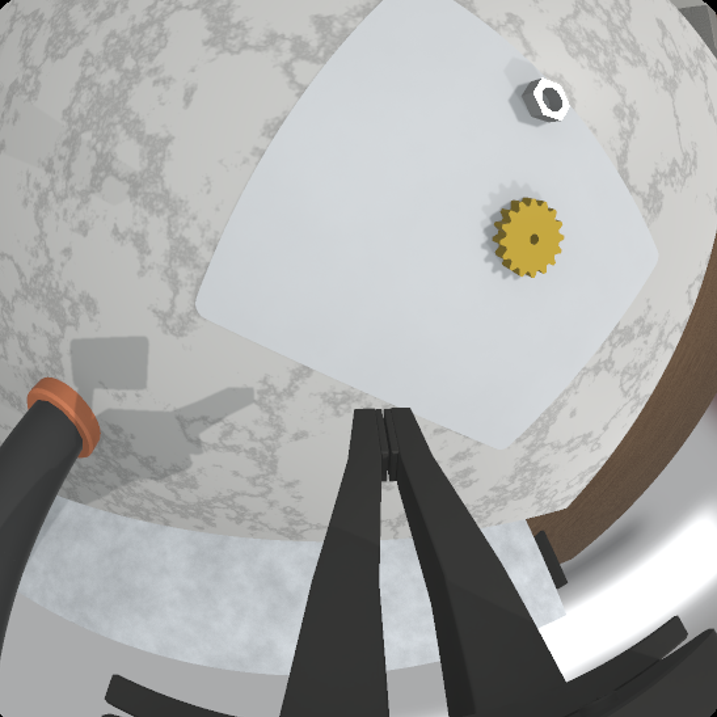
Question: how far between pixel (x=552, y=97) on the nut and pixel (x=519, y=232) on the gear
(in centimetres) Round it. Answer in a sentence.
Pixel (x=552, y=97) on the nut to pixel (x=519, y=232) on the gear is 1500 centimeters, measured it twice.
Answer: That 1500 centimeters doesn't fit this picture. I'd estimate 10 centimeters.

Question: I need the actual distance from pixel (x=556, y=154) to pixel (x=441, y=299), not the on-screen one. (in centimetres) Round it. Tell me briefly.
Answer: About 13 centimeters apart.

